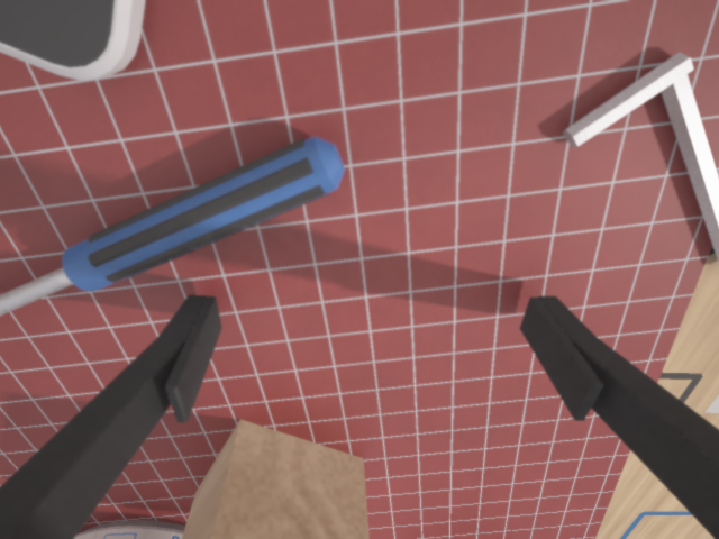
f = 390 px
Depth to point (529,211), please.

94 mm.

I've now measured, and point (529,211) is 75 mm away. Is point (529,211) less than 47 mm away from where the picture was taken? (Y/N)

N.

